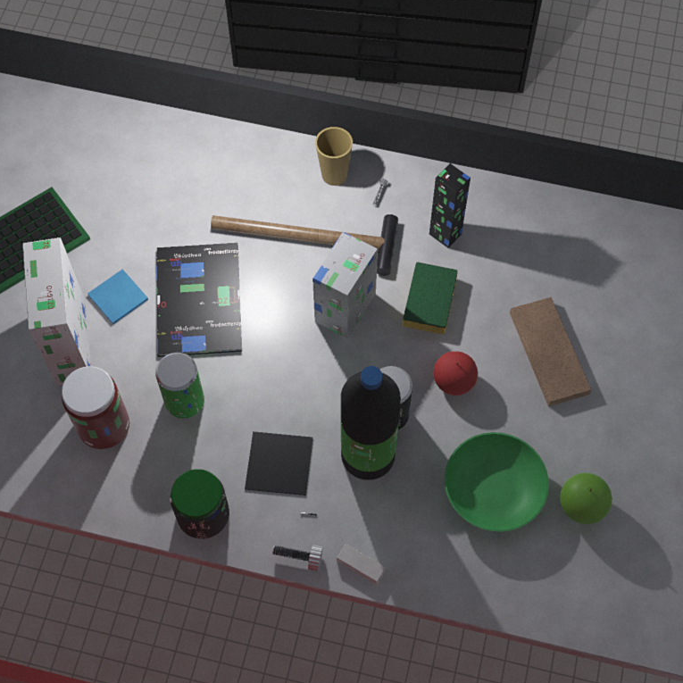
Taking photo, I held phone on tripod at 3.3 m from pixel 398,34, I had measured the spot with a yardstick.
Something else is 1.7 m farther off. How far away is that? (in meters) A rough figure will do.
5 m
